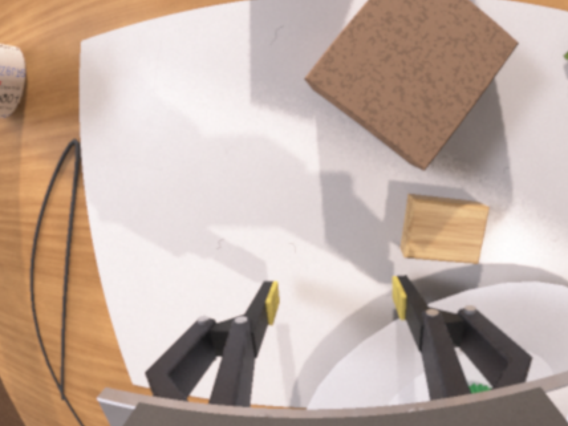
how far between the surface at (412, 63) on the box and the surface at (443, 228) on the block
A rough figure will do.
Going straight from the surface at (412, 63) on the box to the surface at (443, 228) on the block covers 3 inches.
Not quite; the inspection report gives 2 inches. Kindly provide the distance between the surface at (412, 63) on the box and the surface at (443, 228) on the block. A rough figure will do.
Straight-line distance, the surface at (412, 63) on the box to the surface at (443, 228) on the block: 2 inches.
